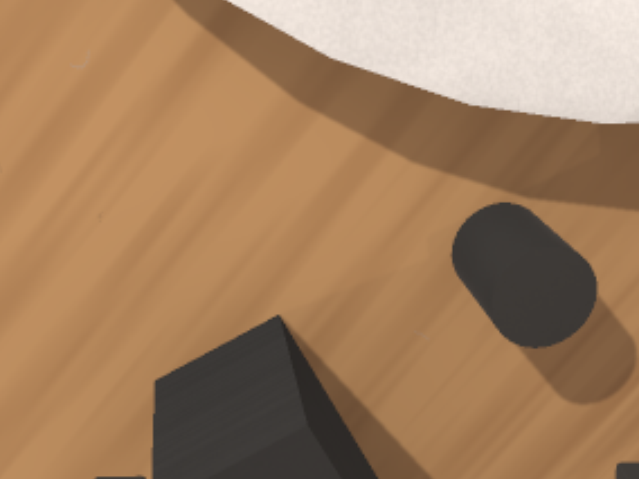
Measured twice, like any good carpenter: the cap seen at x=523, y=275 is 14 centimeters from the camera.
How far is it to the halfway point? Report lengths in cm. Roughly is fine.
7
